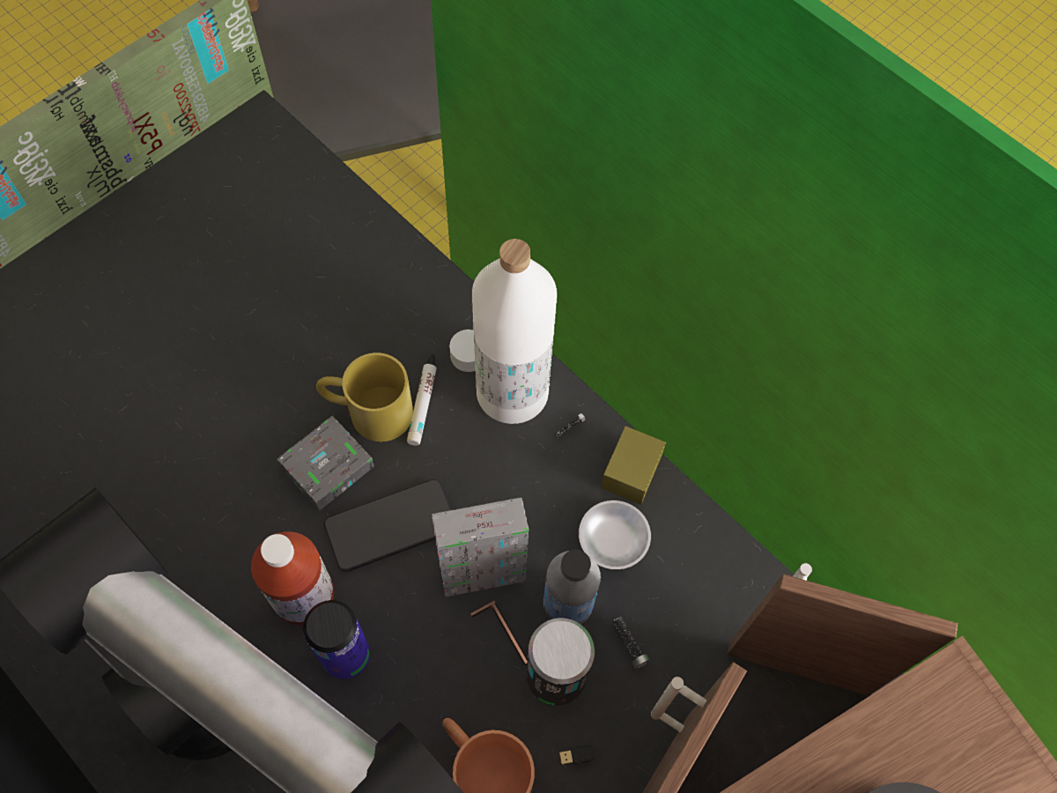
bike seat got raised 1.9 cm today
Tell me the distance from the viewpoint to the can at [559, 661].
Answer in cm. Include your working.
True span ≈ 6.4 cm
Endpoints: (527, 653), (590, 669)
Apparent span = √((590 - 527)² + (669 - 653)²) = 65 px
Focal length ≈ 1130 px
Depth = focal length · true span / apparent span = 1130 · 6.4 / 65 = 111.3 cm
